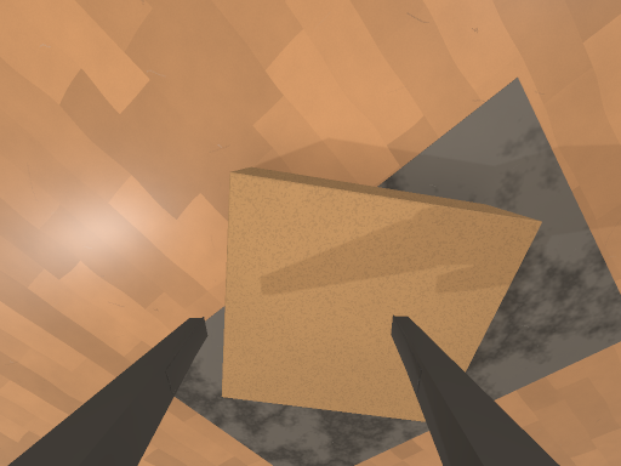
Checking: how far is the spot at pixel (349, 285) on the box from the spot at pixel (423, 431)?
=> About 235 millimeters.
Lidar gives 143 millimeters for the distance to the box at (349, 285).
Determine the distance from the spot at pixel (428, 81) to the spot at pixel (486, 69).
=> About 36 millimeters.
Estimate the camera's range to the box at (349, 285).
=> 143 millimeters.
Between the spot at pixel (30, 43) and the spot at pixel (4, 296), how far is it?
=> About 212 millimeters.
